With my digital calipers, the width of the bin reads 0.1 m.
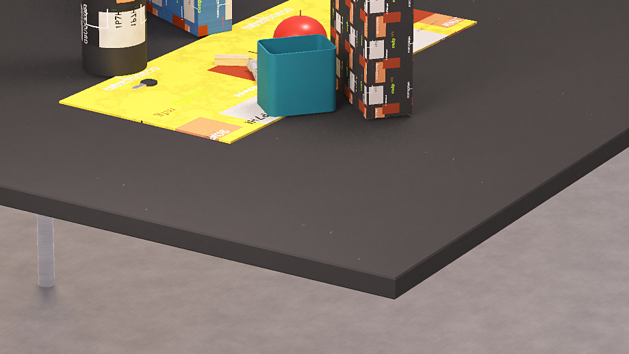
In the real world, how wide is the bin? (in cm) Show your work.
Actual span = 10.0 cm, as given
No estimate is needed, so the answer is 10.0 cm.
